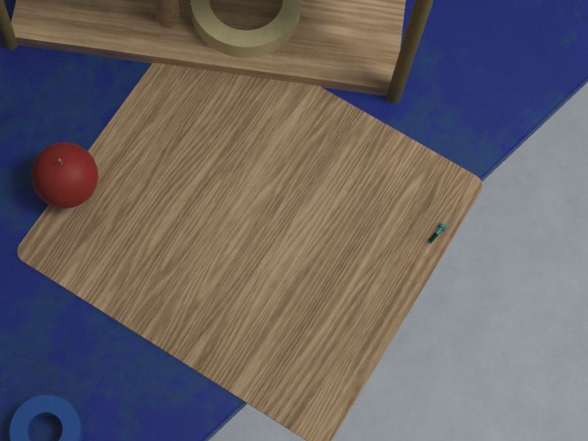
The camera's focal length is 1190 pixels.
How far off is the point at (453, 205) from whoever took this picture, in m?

1.194 meters

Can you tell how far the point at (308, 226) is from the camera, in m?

1.177 meters

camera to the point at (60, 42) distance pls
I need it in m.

1.212 meters

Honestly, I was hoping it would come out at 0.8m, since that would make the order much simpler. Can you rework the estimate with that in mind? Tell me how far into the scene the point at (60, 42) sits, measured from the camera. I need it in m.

1.212 meters

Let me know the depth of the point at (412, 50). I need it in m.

1.117 meters

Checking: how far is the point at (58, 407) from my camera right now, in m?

1.088 meters

